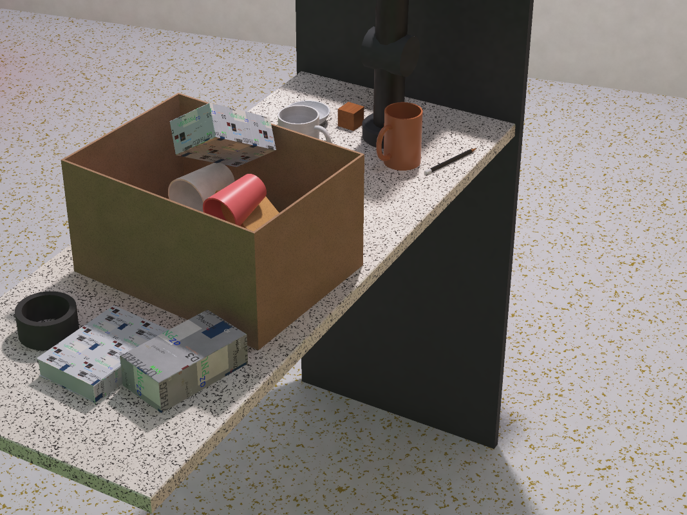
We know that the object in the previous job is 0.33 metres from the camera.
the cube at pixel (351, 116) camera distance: 2.87 metres
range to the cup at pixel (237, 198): 2.27 metres
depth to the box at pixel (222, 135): 2.3 metres
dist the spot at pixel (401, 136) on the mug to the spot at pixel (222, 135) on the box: 0.51 metres
